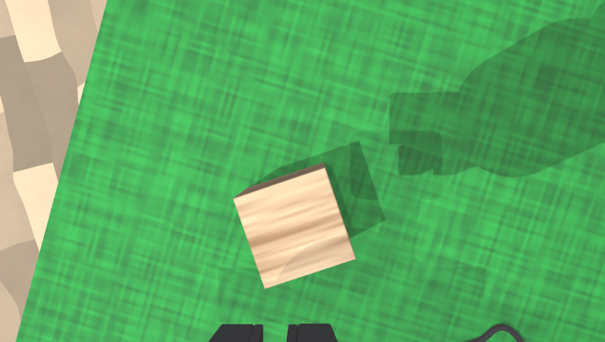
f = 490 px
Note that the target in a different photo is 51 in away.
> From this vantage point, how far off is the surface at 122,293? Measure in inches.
12 in.
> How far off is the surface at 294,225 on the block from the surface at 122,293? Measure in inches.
5 in.
